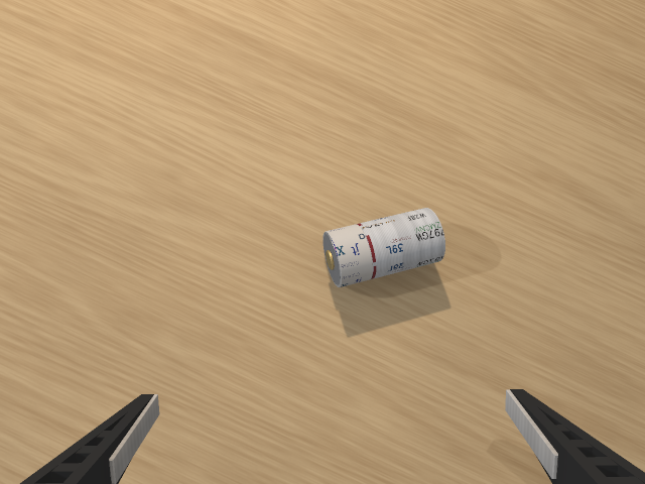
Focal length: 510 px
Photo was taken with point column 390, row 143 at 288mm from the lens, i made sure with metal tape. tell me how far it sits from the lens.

288mm.

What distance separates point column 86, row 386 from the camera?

227mm.

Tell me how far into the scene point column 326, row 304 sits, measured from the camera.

253mm.

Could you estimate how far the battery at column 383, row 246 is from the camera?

237mm.

